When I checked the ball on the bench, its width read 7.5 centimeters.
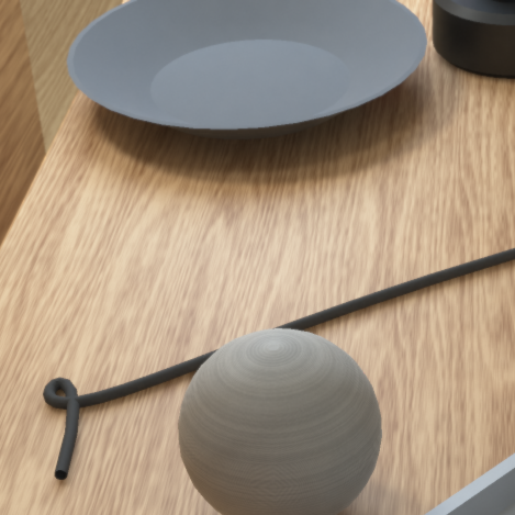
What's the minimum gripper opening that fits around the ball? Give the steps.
Real span ~ 7.5 cm (your figure)
Answer: 7.5 cm
